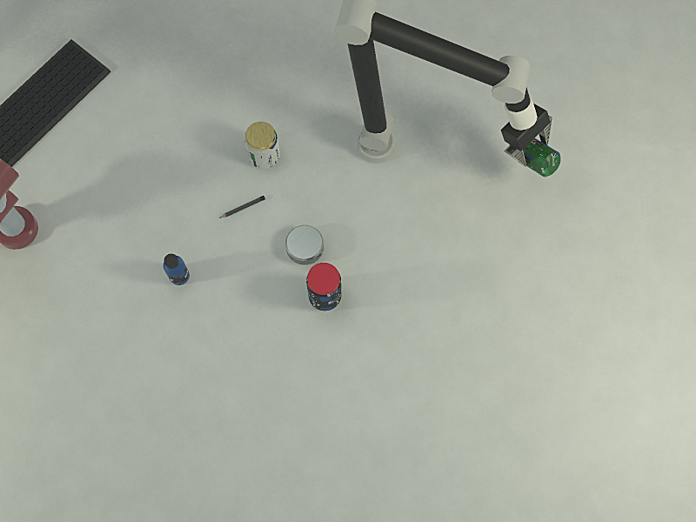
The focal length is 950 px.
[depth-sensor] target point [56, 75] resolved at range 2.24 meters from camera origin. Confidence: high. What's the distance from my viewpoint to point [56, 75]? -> 2.24 meters
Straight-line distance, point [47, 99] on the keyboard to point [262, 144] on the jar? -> 0.55 meters
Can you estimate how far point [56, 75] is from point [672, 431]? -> 1.61 meters
